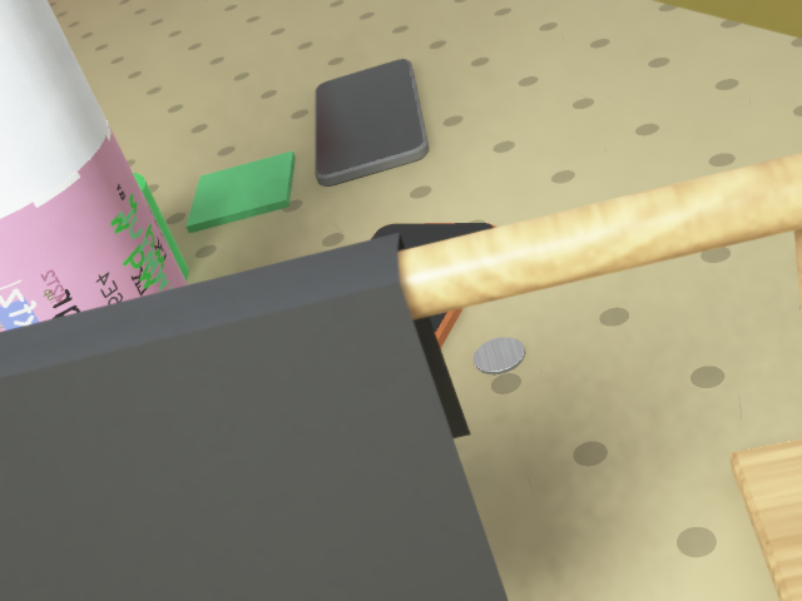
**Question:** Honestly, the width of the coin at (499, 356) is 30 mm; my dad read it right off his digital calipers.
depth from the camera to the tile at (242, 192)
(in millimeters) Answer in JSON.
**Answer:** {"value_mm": 870}

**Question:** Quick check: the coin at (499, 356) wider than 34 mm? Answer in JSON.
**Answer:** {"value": false}

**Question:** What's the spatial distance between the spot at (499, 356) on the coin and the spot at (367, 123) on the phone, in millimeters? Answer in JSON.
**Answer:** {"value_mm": 351}

